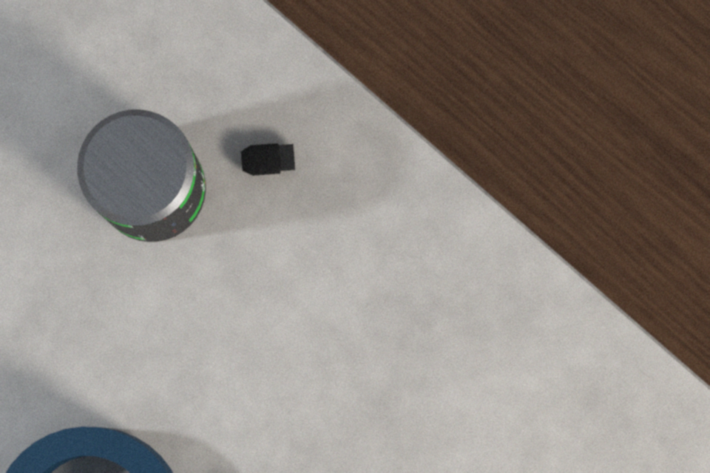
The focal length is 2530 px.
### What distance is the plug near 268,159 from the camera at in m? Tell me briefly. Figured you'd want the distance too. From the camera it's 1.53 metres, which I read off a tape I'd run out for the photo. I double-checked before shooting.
Using the given value, 1.53 metres.

